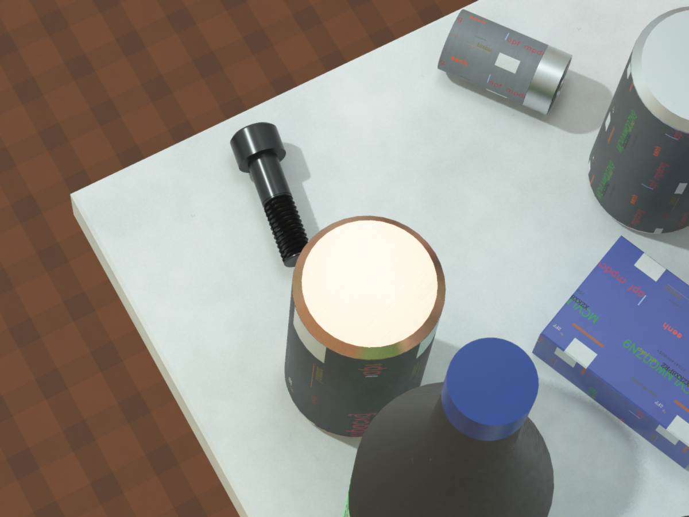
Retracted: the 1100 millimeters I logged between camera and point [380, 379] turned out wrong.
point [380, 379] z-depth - 858 millimeters.
